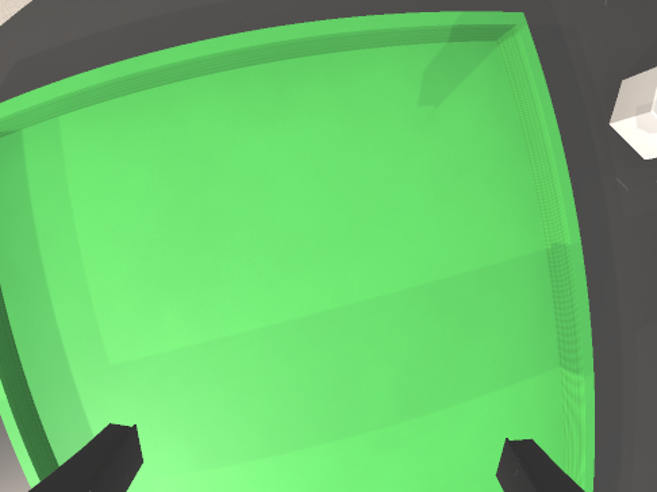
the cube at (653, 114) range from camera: 17.1 centimeters.
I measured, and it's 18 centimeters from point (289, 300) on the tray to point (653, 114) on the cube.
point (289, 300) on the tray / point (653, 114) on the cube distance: 18 centimeters.
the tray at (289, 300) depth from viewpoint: 16 centimeters.
